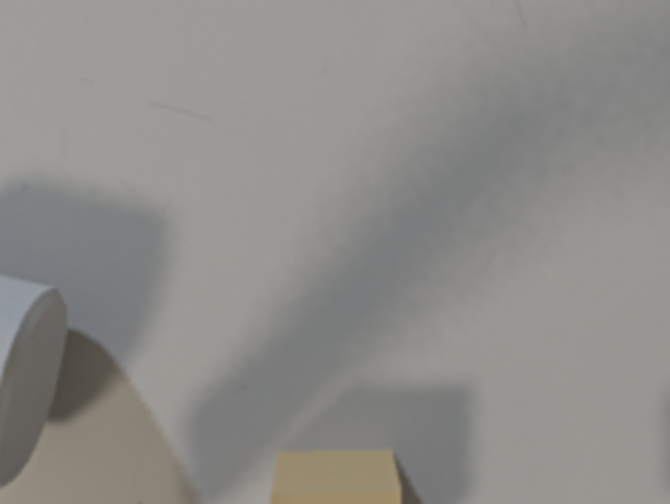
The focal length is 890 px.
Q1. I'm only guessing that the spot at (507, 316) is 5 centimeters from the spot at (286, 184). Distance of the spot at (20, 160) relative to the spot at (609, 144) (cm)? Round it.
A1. roughly 12 centimeters

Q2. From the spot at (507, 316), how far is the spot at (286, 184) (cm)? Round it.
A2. roughly 6 centimeters

